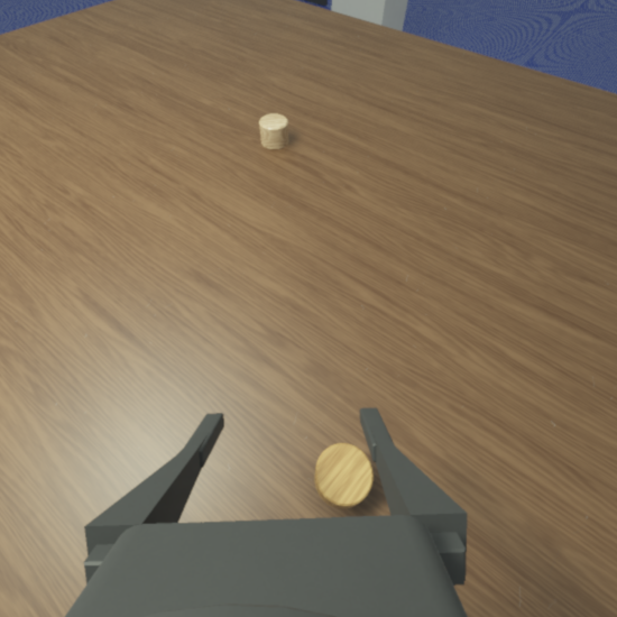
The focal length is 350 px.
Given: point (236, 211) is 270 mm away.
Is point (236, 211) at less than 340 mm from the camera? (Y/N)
Y

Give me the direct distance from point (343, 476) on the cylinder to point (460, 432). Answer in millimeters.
About 68 mm

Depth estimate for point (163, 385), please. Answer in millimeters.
About 193 mm

